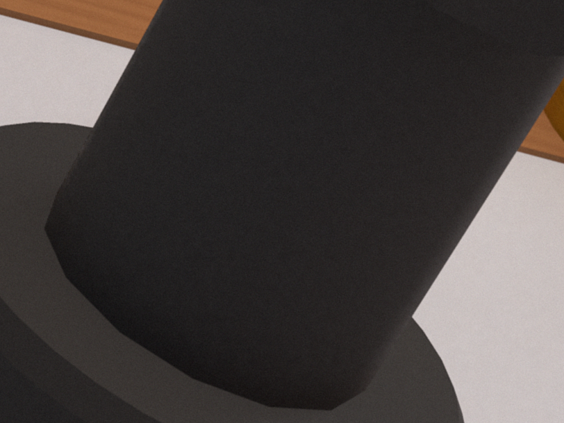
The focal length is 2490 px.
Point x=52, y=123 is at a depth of 42 cm.
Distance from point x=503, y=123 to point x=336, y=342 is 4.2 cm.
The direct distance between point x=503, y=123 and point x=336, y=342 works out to 4.2 cm.
